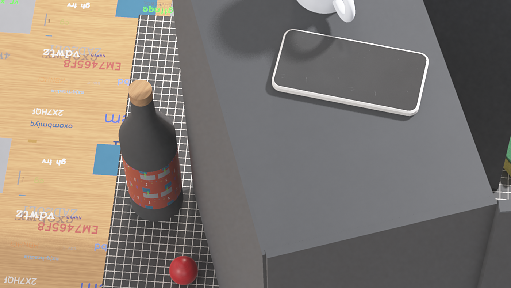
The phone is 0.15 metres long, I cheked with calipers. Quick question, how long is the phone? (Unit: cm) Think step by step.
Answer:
Real size ≈ 15.0 cm (from the question)
No estimate is needed, so the answer is 15.0 cm.
